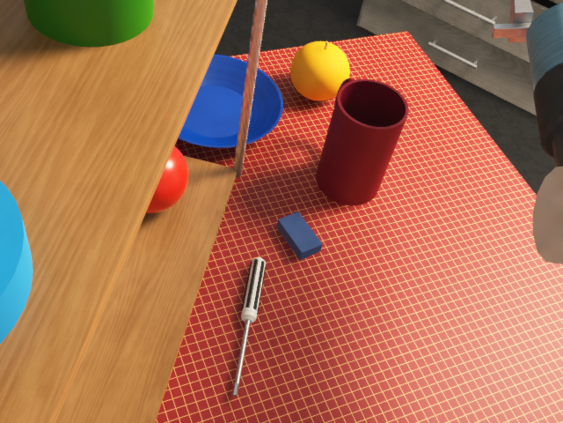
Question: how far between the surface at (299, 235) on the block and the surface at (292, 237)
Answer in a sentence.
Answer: The distance is about 0.8cm.

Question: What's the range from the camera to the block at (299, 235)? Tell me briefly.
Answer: 65.5cm, roughly.

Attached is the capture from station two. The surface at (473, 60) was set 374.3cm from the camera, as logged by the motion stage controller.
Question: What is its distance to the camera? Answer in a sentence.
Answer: No need to estimate: it's 374.3cm.

